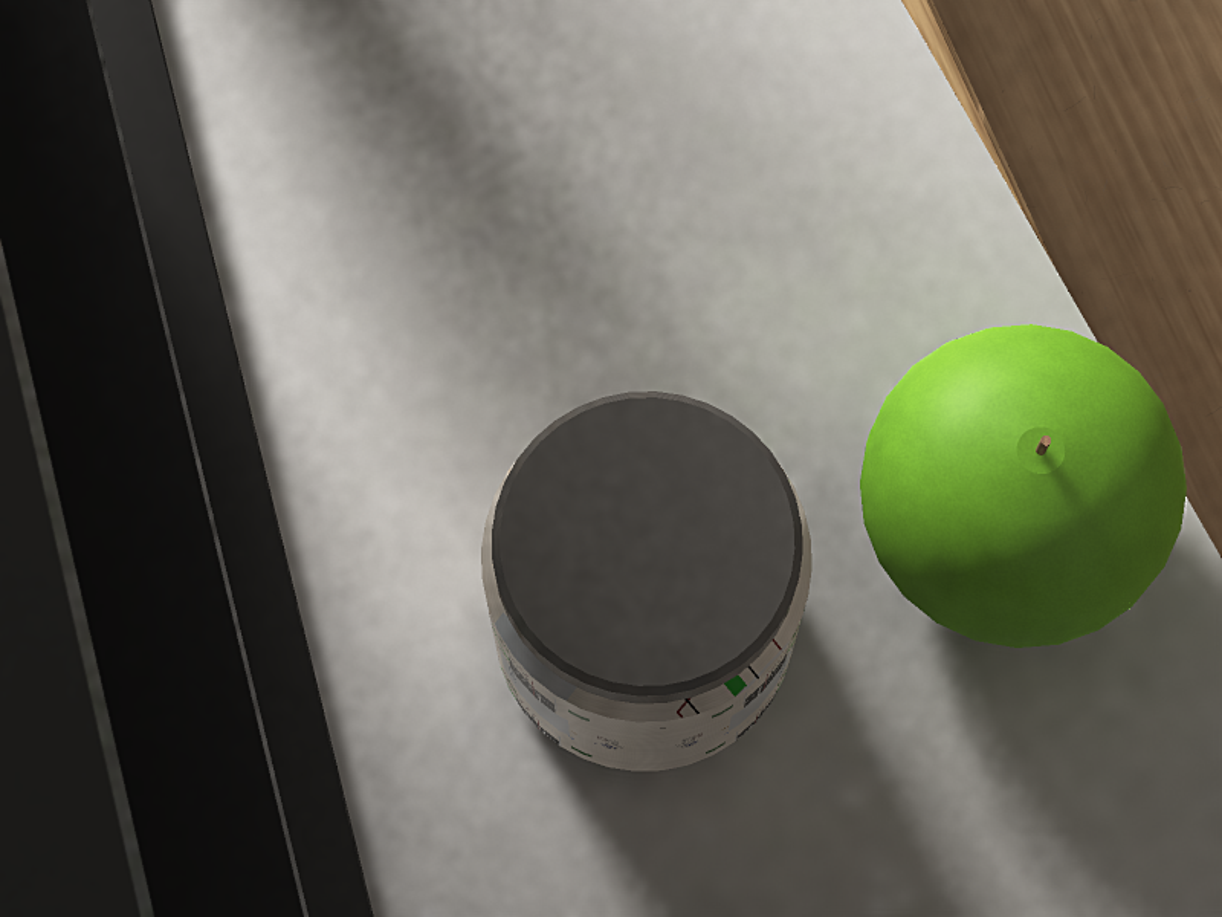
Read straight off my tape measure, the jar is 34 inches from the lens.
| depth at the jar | 34 inches |
